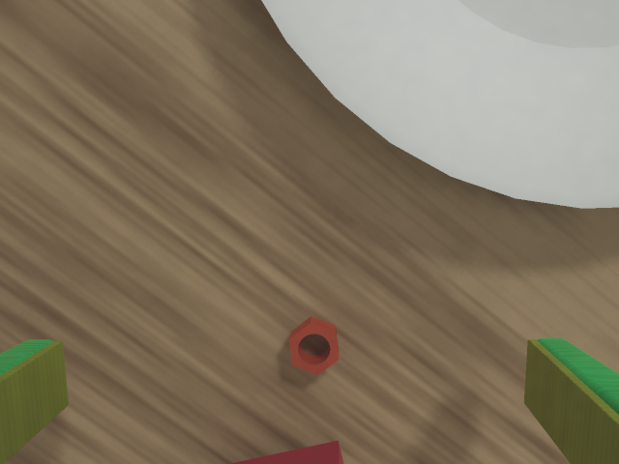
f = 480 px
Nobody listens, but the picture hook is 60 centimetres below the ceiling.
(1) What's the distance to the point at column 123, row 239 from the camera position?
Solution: 13 centimetres.
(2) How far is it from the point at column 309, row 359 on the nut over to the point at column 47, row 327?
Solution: 7 centimetres.
